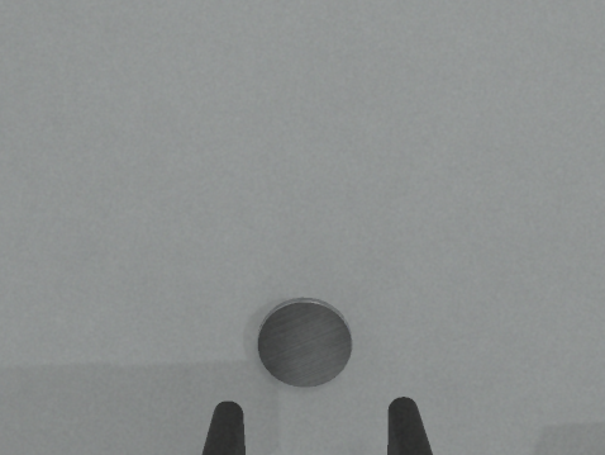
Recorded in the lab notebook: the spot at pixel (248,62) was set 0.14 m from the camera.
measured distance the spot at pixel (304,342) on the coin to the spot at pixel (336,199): 0.038 m.
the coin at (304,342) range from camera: 0.156 m.
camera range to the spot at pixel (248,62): 0.14 m.
